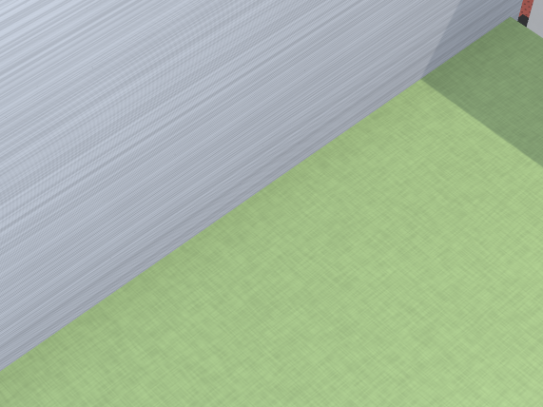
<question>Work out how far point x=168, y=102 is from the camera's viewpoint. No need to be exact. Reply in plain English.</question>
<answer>The camera sees point x=168, y=102 at a depth of 72 cm.</answer>
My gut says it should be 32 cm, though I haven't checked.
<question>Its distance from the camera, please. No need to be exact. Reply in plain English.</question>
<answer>Along the camera's viewing axis, point x=168, y=102 is 72 cm out.</answer>
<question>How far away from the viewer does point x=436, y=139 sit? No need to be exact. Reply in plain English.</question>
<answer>The scene depth at point x=436, y=139 is 90 cm.</answer>
